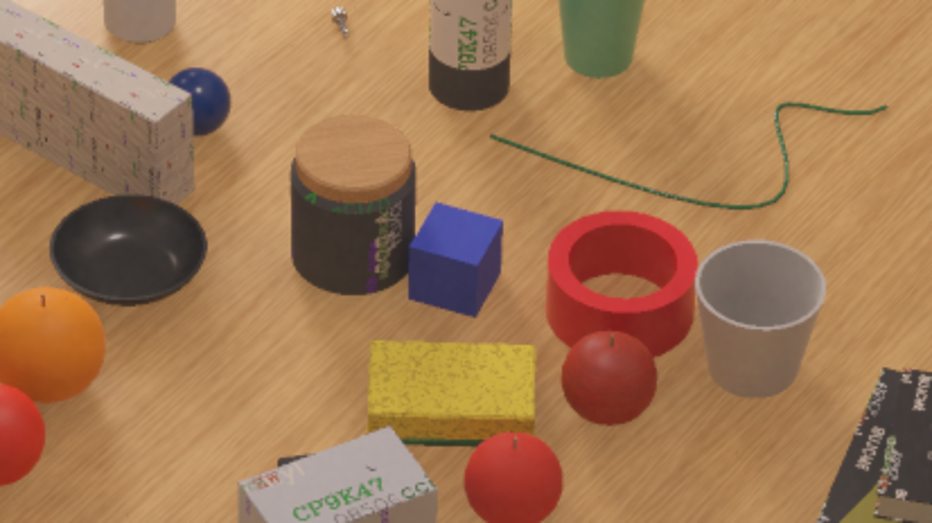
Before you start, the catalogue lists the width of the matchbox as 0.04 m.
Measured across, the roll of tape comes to 0.1 m.
